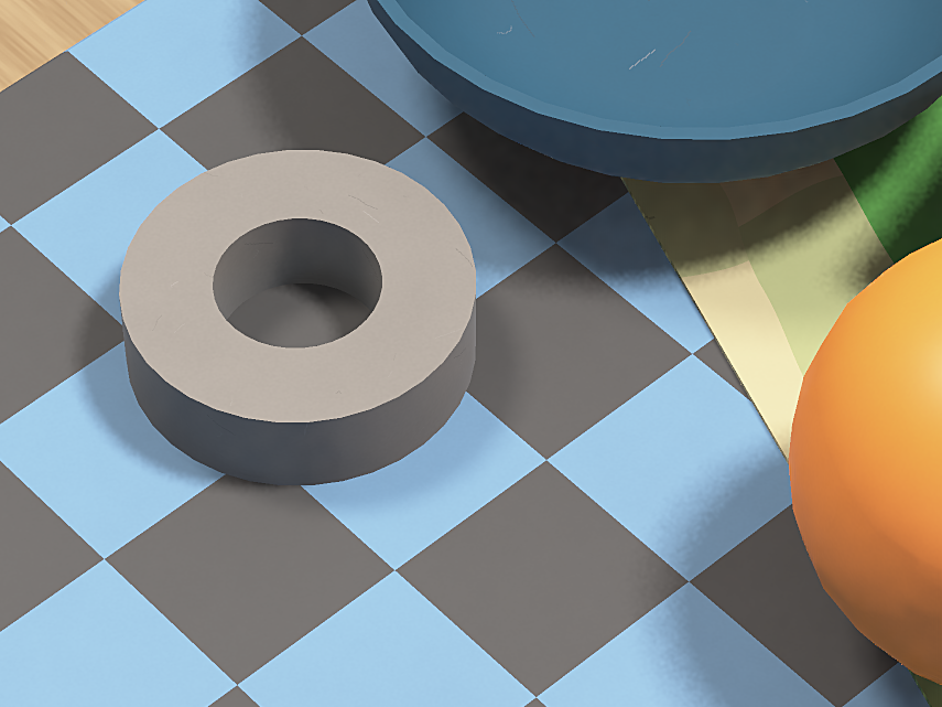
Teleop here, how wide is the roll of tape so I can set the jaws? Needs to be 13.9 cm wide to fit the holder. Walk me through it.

Depth ≈ 73.2 cm
Opposite edges: (121, 317), (475, 317)
Size in the image = 475 - 121 = 354 px
Focal length ≈ 3920 px
True size = depth × size in the image / focal length = 73.2 × 354 / 3920 = 6.6 cm
